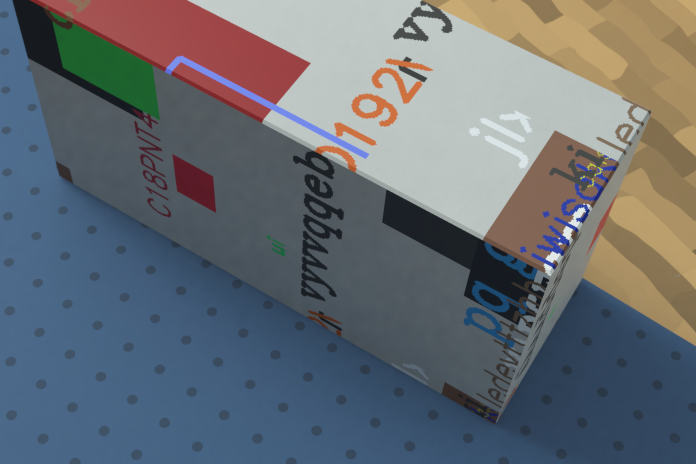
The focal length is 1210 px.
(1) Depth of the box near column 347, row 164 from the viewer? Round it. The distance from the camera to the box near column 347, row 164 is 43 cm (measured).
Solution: 43 cm.
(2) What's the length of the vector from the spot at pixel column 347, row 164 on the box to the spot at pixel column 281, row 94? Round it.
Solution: 4 cm.
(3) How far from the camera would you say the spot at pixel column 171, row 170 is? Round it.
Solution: 51 cm.
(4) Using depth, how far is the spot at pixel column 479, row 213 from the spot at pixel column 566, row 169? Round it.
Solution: 4 cm.
